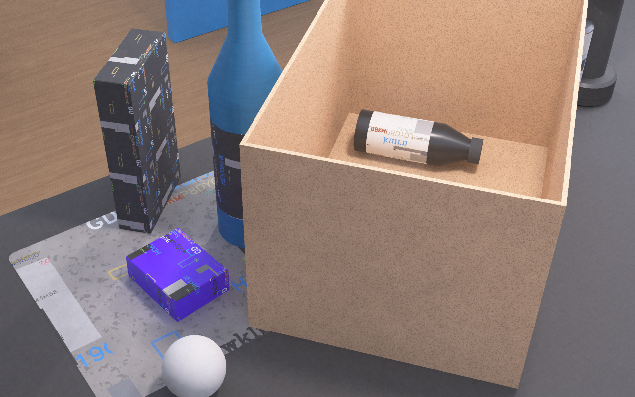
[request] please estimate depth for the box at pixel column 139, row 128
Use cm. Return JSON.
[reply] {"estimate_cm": 86.9}
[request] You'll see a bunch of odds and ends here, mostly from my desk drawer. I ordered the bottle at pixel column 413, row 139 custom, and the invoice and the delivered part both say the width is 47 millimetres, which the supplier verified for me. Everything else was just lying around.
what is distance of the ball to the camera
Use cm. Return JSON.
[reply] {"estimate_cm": 72}
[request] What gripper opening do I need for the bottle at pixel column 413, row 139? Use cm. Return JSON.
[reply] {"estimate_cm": 4.7}
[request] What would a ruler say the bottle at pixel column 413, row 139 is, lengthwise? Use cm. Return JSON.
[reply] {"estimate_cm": 14.2}
